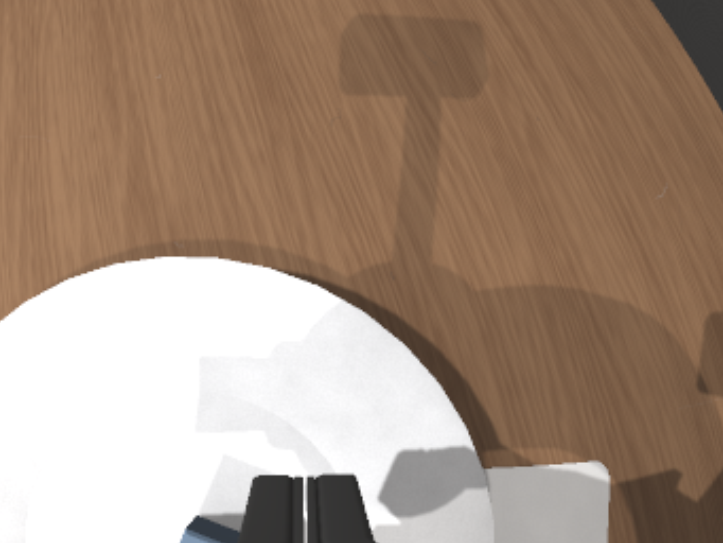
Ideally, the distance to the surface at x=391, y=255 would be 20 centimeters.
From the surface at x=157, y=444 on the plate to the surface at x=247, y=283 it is 6.3 centimeters.
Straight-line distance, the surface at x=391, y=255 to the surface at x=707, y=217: 17.4 centimeters.
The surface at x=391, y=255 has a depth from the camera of 21.1 centimeters.
